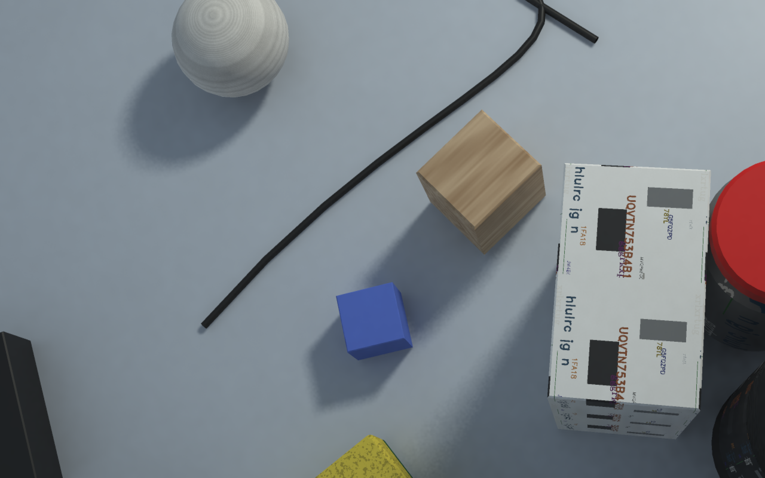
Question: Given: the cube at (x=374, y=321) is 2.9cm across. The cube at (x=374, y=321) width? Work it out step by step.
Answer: Real span = 2.9 cm (your figure)
There's nothing to calculate: the width is 2.9 cm.
